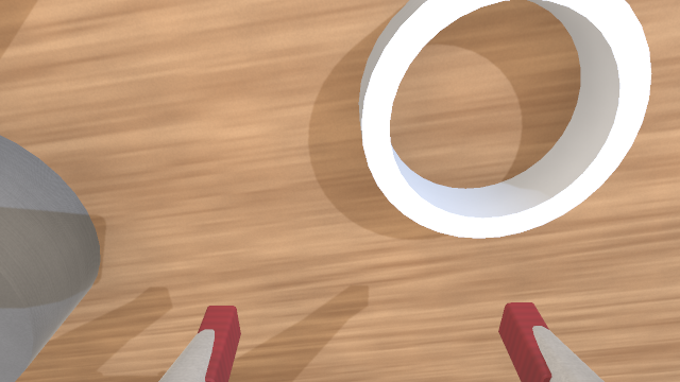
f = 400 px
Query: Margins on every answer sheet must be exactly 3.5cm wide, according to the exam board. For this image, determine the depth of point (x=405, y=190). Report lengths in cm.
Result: 14.8cm
